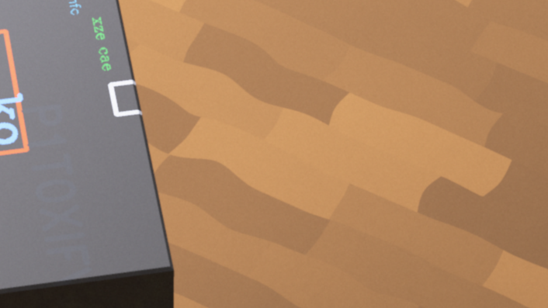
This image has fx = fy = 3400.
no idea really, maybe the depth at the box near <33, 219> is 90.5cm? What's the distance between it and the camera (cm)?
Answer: The box near <33, 219> sits about 80.8cm away.
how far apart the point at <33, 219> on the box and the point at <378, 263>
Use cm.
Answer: Straight line: 22.2cm.
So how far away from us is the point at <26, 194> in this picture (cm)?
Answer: The depth is 81.2cm.
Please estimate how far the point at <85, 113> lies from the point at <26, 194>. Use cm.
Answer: approx 2.8cm
